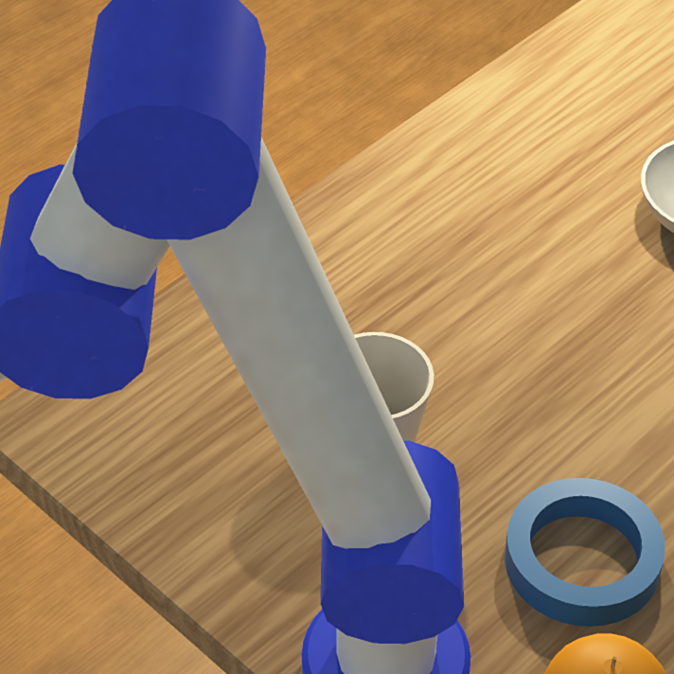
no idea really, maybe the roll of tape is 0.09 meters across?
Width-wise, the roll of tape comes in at 0.11 meters.
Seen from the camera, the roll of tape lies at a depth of 1.24 meters.
